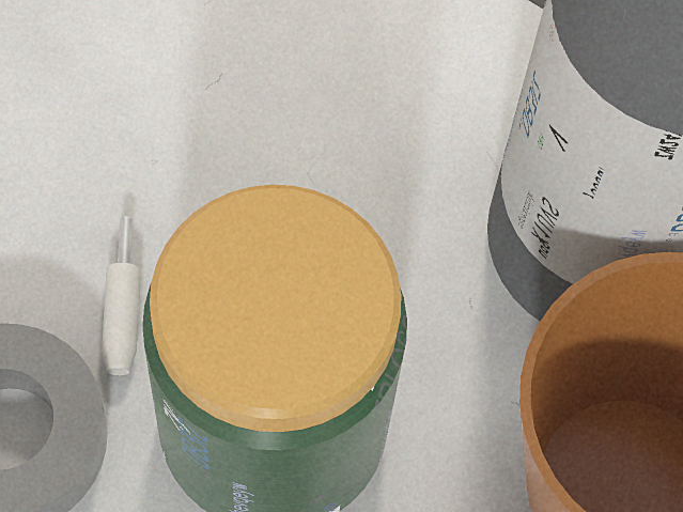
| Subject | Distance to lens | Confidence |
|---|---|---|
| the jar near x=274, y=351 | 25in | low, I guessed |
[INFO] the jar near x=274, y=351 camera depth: 19in
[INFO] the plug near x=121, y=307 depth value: 24in
